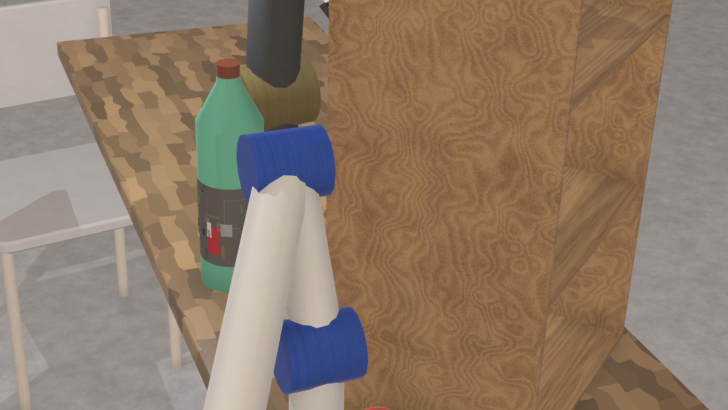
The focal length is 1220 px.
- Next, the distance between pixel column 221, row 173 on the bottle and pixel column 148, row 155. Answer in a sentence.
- They're about 48.5cm apart.
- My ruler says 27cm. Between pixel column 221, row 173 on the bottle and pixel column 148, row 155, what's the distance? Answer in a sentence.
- It comes to 27cm.
